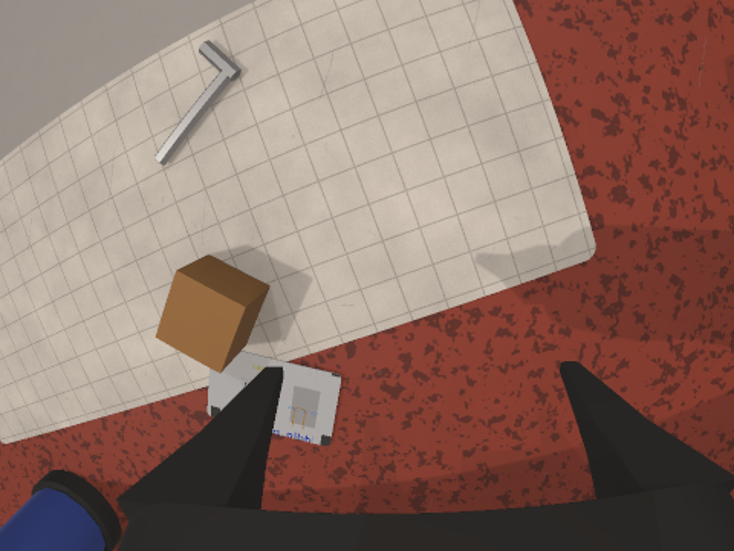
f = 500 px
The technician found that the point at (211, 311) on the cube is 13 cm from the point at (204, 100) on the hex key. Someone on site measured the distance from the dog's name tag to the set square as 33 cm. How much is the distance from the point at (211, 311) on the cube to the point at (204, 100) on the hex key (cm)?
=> 13 cm.
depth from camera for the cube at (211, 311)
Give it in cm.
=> Approximately 28 cm.
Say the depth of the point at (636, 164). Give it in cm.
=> Approximately 27.7 cm.
